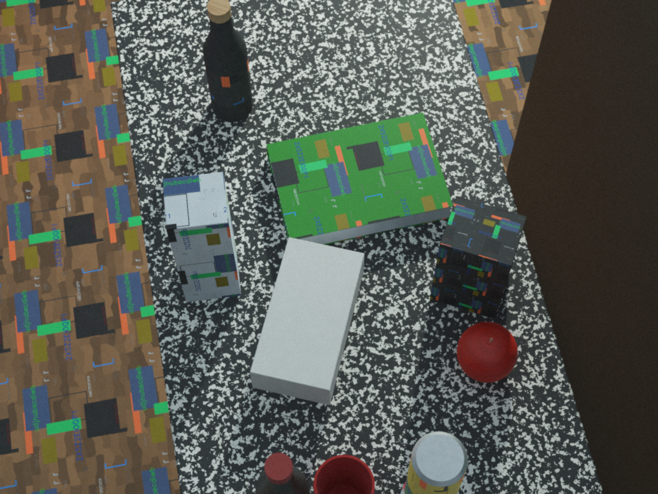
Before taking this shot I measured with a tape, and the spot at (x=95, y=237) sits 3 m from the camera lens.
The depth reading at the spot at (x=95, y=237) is 3 m.
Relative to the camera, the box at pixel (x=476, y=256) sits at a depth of 1.65 m.
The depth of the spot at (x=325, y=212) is 1.84 m.
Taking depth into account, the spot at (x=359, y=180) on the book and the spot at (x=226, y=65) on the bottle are 0.28 m apart.
